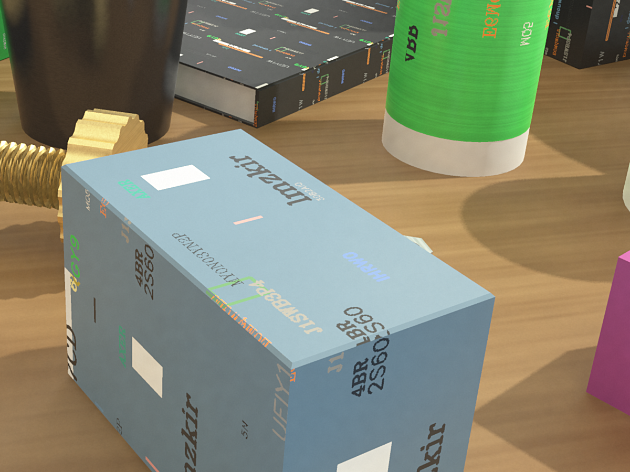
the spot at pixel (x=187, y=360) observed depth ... 9 in
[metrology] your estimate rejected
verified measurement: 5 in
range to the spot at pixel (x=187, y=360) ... 5 in
